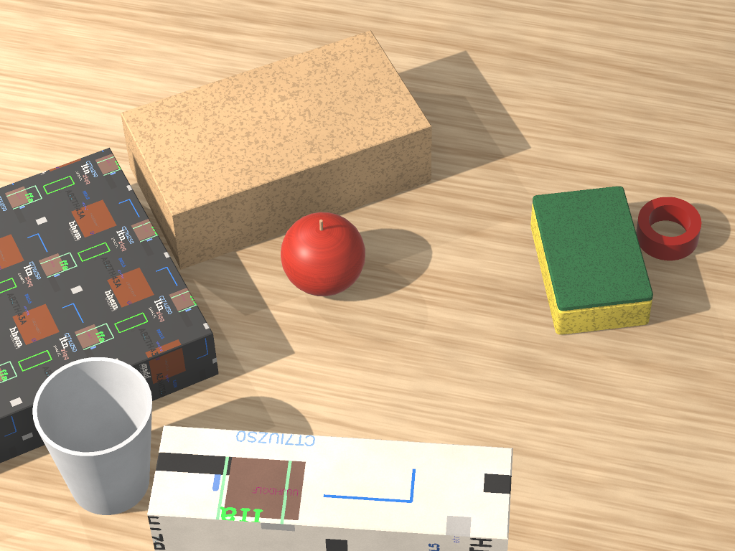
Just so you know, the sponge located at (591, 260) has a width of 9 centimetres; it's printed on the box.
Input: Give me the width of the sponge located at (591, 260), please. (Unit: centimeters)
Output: 9
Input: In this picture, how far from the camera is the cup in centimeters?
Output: 163
